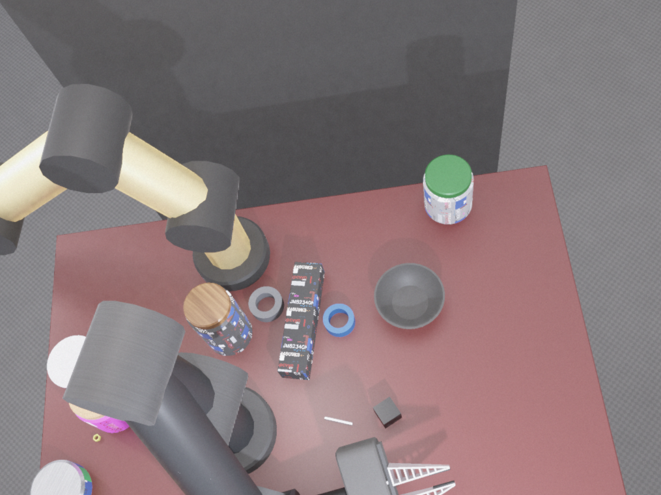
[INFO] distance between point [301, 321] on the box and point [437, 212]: 0.278 meters.
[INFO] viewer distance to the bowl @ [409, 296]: 1.217 meters.
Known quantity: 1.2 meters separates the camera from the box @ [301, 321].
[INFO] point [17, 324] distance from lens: 2.27 meters.
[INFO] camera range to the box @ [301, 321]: 1.2 meters.
